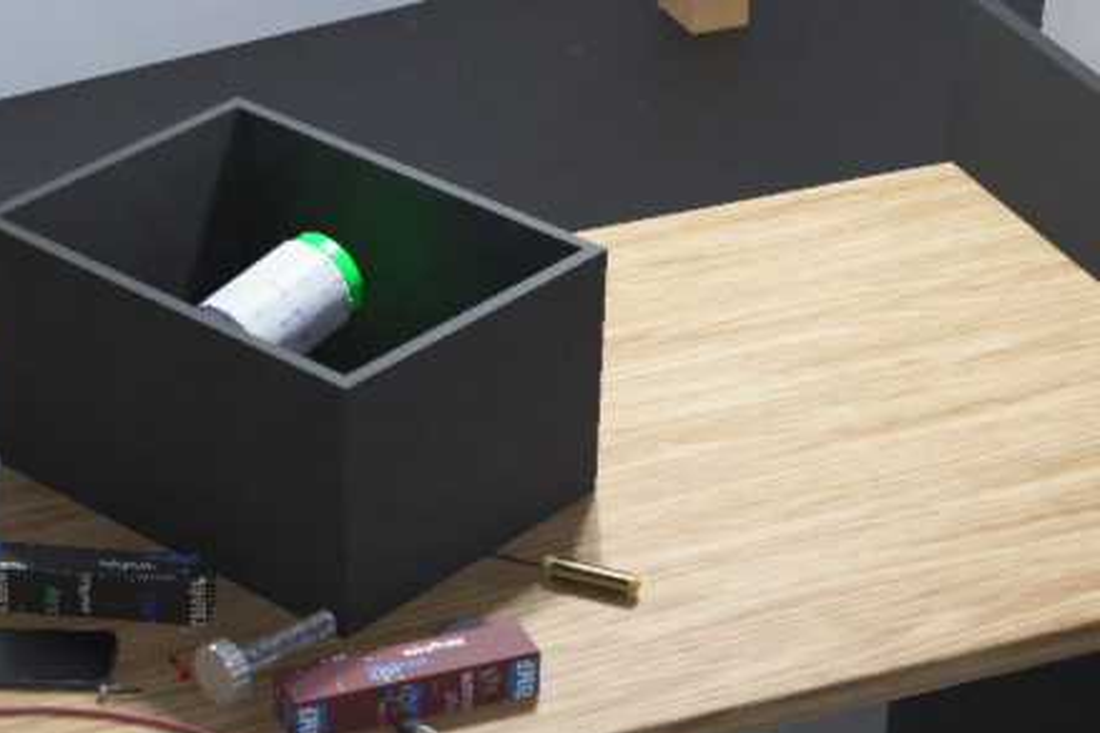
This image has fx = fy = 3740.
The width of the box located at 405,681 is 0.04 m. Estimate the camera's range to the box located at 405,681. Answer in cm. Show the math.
True span ≈ 4.0 cm (given)
Endpoints: (399, 647), (413, 713)
Apparent span = √((413 - 399)² + (713 - 647)²) = 67 px
Depth = focal length · true span / apparent span = 3740 · 4.0 / 67 = 223.3 cm
